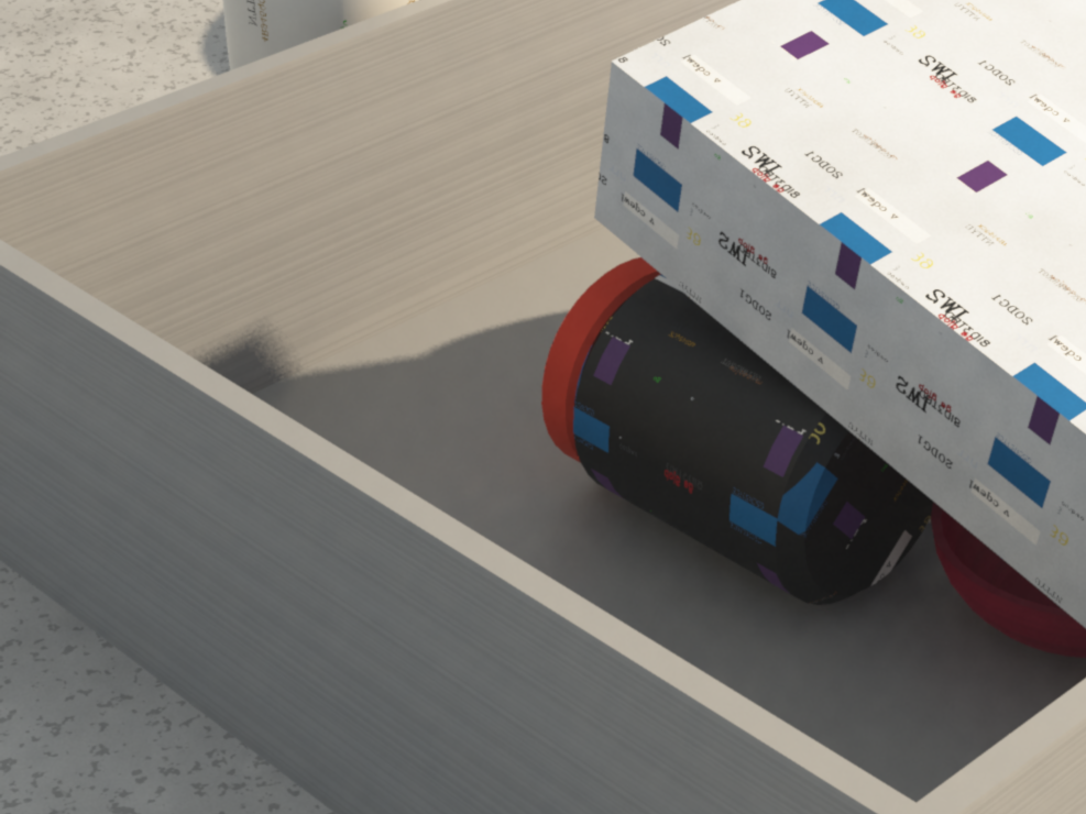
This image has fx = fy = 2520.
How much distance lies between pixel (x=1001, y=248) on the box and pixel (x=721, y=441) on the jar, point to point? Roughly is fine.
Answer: 11 centimeters
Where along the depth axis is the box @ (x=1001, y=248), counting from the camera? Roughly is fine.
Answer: 69 centimeters
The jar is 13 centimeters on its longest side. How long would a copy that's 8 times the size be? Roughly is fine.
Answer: 104 centimeters
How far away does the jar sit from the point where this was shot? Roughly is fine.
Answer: 76 centimeters
